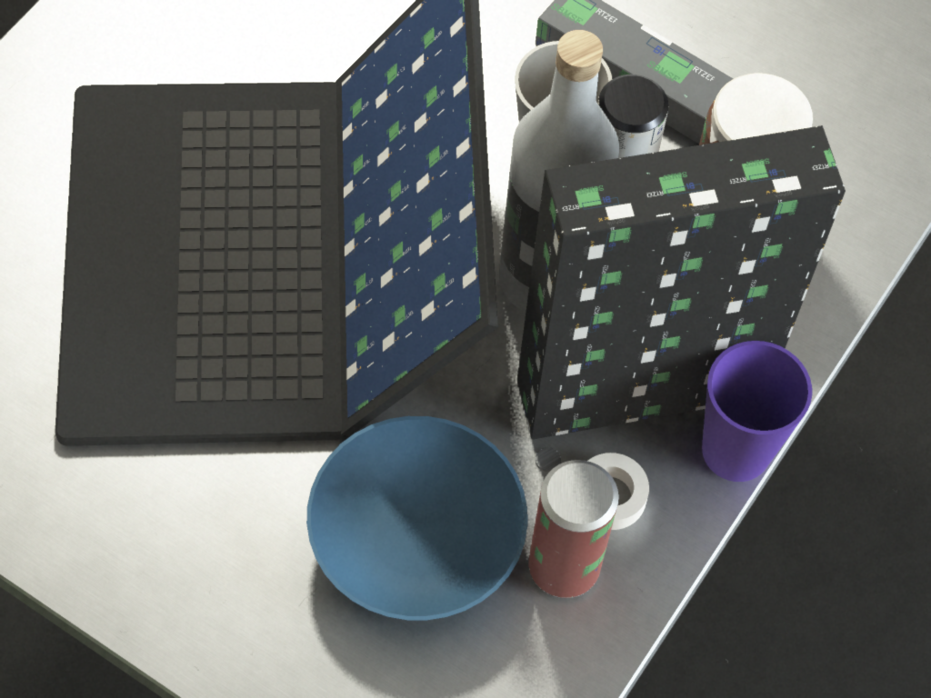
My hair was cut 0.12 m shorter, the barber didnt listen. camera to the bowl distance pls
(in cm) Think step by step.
True span ≈ 15.9 cm
Opposite edges: (306, 518), (526, 518)
Span in pixels = 526 − 306 = 220 px
Focal length ≈ 2000 px
Depth = focal length × true span ÷ span in pixels = 2000 × 15.9 ÷ 220 = 144.5 cm
